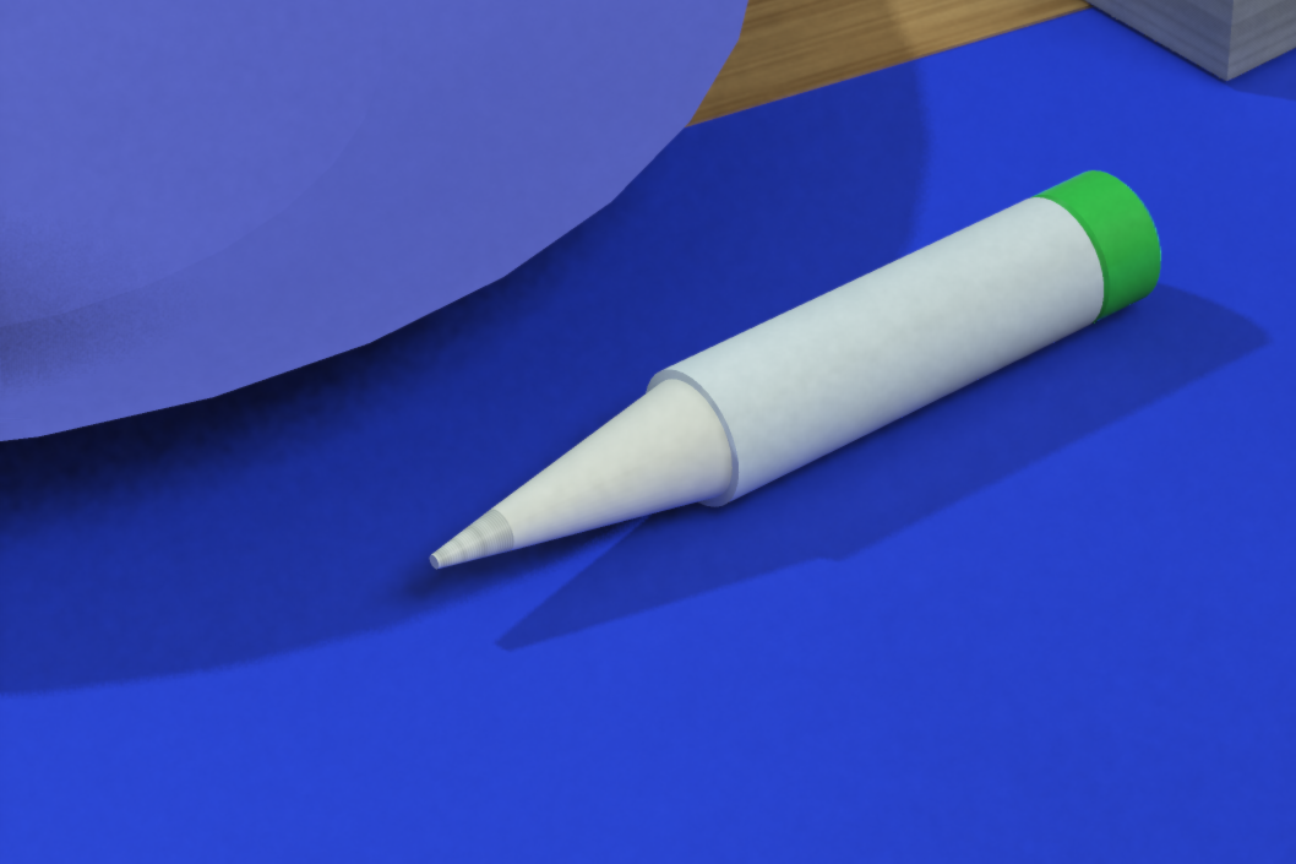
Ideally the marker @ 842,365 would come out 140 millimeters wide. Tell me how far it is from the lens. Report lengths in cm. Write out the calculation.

Physical span ≈ 1.7 cm
Edge pixels: (759, 325), (823, 455)
Apparent span = √((823 − 759)² + (455 − 325)²) = 145 px
Focal length ≈ 5010 px
Distance = focal length × physical span ÷ apparent span = 5010 × 1.7 ÷ 145 = 58.7 cm
